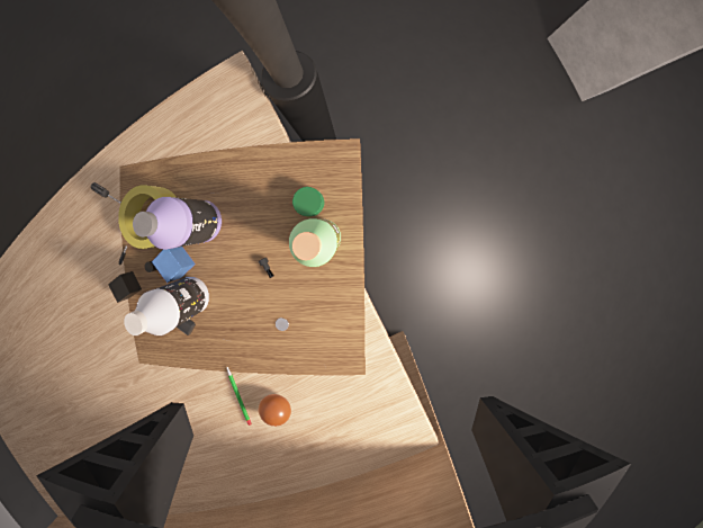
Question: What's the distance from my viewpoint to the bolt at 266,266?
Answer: 51.8cm

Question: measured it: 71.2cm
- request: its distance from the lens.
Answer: 71.2cm

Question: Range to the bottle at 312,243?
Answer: 49.7cm

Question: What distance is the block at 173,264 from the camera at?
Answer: 66.6cm

